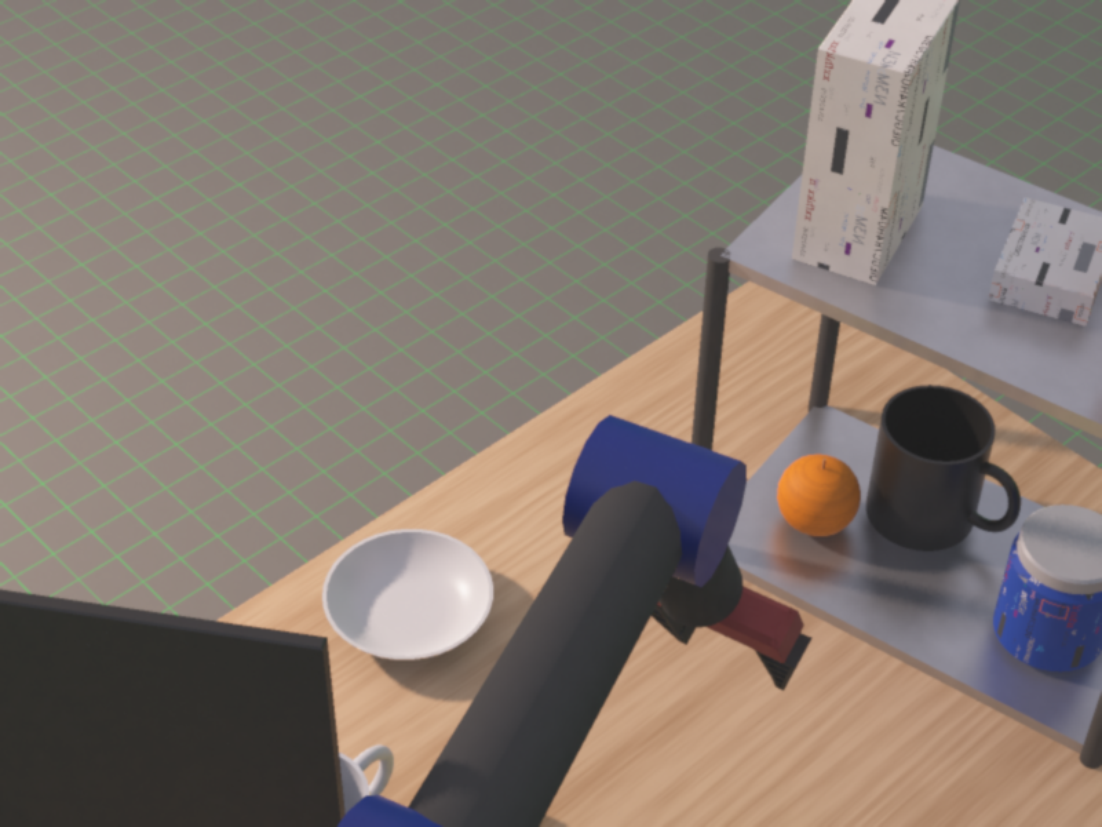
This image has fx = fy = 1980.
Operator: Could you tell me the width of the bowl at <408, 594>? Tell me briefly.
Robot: The physical width of the bowl at <408, 594> comes out to 0.13m.
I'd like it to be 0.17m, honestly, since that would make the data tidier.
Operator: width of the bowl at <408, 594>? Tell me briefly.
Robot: The width across the bowl at <408, 594> works out to 0.13m.
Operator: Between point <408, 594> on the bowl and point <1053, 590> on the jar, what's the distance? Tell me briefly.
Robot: The 3D distance between point <408, 594> on the bowl and point <1053, 590> on the jar comes to 0.48m.
